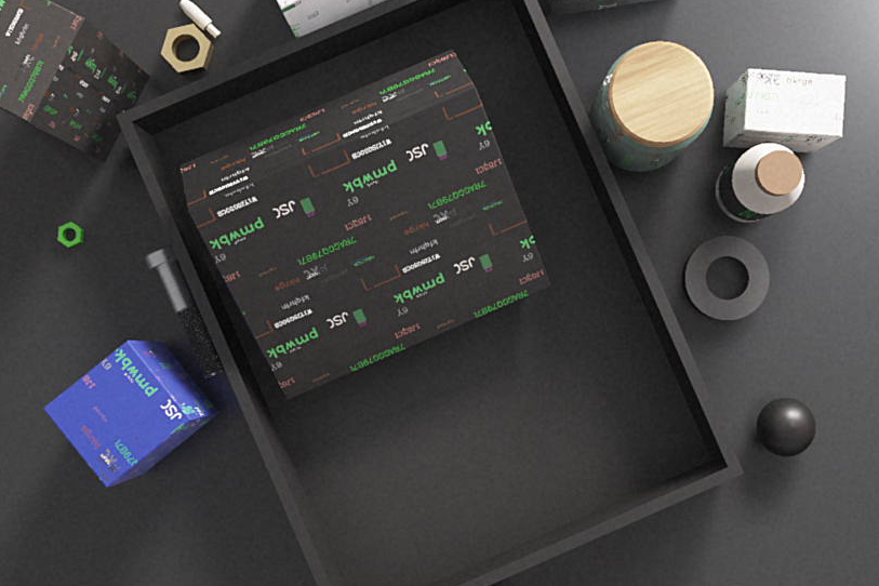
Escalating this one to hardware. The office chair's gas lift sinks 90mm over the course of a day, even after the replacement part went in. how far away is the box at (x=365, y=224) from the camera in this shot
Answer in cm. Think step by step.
Actual size: about 20.0 cm
Edges: (227, 285), (505, 166)
Size in the image = sqrt((505 - 227)^2 + (285 - 166)^2) = 302 px
Focal length: about 1610 px
Distance from the camera = focal length * actual size / size in the image = 1610 * 20.0 / 302 = 106.6 cm
